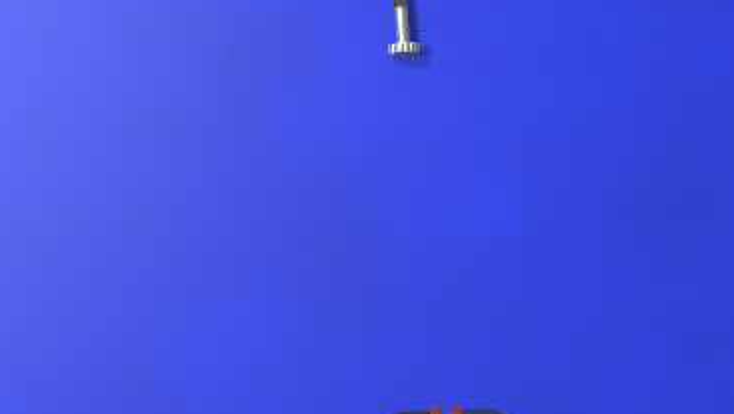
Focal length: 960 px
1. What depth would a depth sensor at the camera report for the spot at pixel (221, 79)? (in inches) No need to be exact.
11 in.
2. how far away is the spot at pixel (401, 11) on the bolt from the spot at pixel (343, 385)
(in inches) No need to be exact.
It comes to 4 in.
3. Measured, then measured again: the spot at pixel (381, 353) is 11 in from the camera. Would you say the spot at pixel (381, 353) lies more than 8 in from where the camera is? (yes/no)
yes
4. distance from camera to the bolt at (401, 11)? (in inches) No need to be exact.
11 in.
